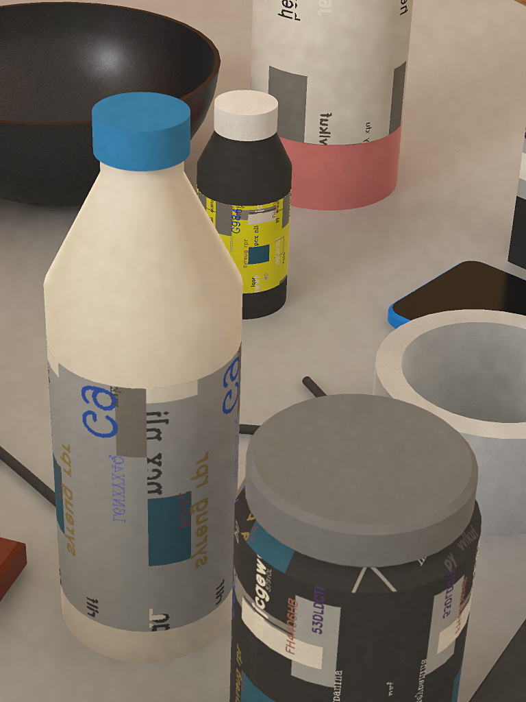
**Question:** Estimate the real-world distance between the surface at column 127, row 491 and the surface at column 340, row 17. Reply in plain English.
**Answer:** Looks like 371 mm.

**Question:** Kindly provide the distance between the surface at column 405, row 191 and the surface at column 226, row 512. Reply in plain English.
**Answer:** 386 mm or so.

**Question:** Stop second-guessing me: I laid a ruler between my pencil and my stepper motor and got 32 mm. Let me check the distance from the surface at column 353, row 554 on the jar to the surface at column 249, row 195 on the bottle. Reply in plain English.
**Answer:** About 322 mm apart.

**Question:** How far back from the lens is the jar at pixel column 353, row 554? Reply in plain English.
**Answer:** 399 mm or so.

